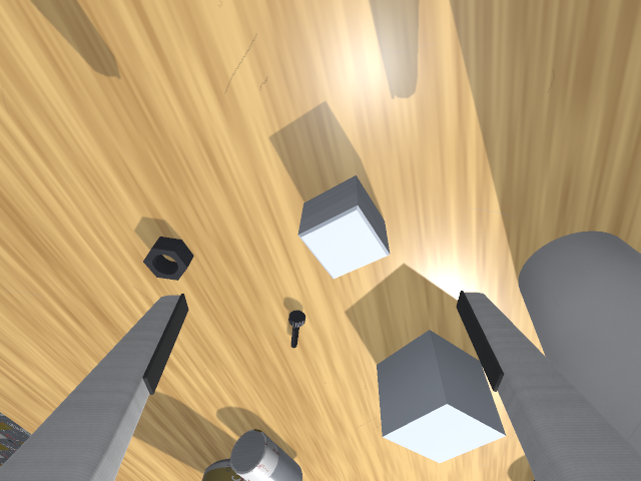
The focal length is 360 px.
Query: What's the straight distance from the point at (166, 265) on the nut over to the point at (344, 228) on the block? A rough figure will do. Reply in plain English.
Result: Somewhere around 10 centimetres.
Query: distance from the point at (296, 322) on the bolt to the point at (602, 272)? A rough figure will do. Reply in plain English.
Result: Roughly 14 centimetres in a straight line.
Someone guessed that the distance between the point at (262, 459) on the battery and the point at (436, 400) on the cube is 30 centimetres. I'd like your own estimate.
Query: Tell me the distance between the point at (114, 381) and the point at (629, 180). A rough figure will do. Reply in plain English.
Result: Just about 20 centimetres.
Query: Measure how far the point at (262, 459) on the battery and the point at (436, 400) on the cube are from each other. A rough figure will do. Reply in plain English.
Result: 16 centimetres
